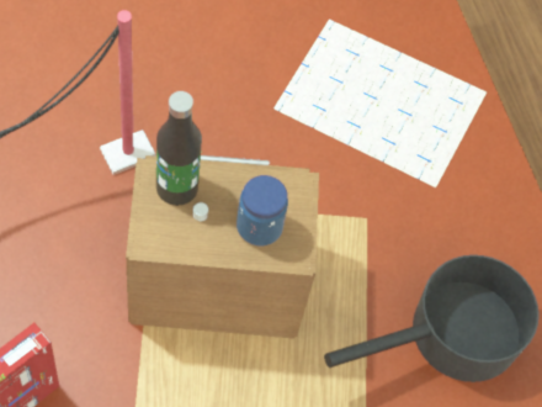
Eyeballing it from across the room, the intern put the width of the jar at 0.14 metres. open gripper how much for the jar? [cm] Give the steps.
Depth ~ 166.9 cm
Endpoints: (239, 207), (284, 213)
Size in the image = sqrt((284 - 239)**2 + (213 - 207)**2) = 45 px
Focal length ~ 1260 px
Physical size = depth * size in the image / focal length = 166.9 * 45 / 1260 = 6.0 cm
